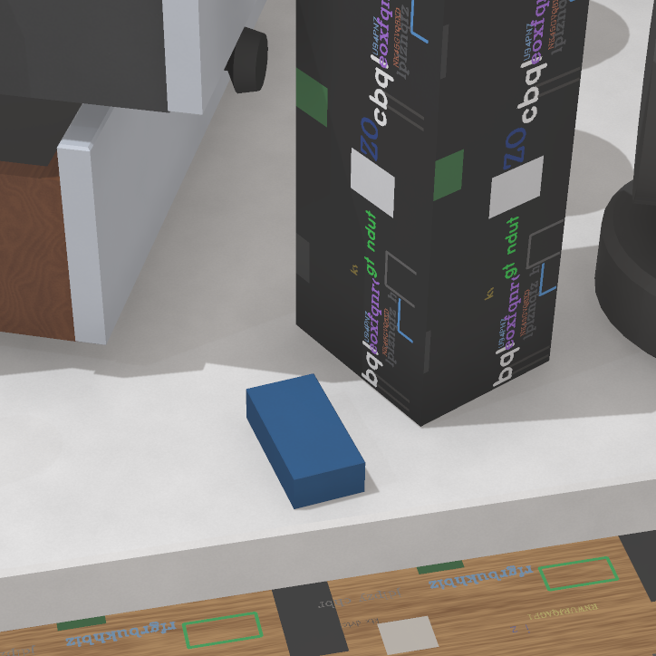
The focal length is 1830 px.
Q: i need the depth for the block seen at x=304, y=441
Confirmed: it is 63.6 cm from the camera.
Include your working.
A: Distance = 63.6 cm, as given
There's nothing to calculate: the depth is 63.6 cm.
